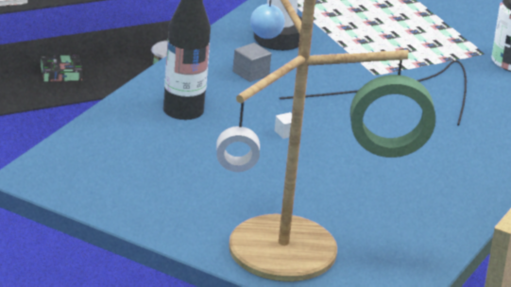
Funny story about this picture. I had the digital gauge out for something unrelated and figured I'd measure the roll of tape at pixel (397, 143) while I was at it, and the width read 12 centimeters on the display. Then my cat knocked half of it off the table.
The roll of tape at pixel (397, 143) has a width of 12 centimeters.
